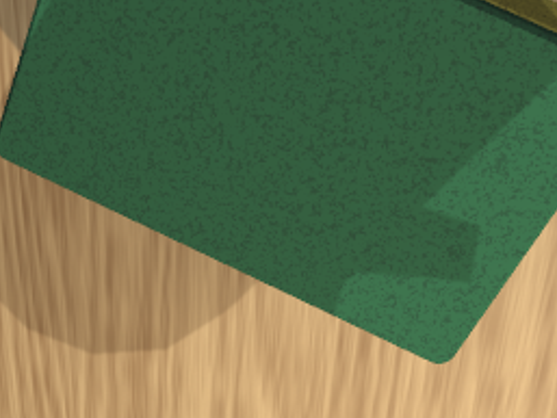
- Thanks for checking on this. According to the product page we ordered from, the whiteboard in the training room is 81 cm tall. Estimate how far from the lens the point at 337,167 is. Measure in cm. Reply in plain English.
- The point at 337,167 is at a depth of 19.3 cm.
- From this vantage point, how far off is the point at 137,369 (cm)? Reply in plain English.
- The distance from the camera to the point at 137,369 is 27.2 cm.
